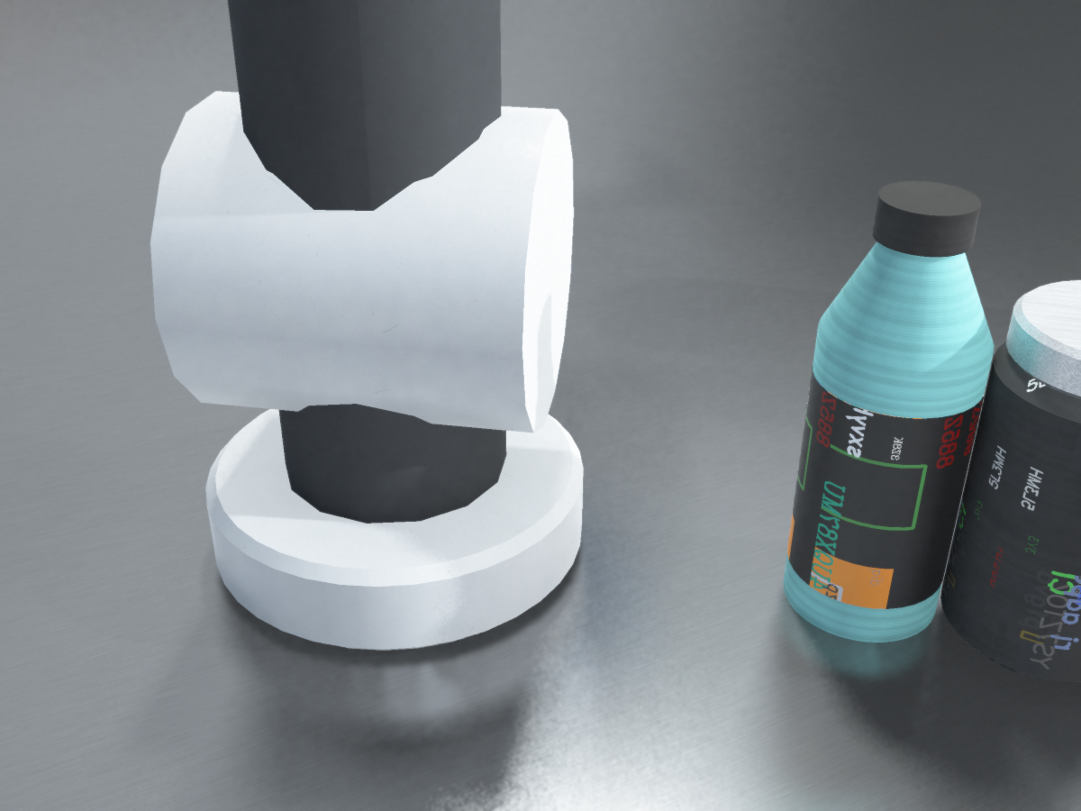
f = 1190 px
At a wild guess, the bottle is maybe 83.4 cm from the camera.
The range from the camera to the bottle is 36.9 cm.
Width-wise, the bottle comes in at 5.3 cm.
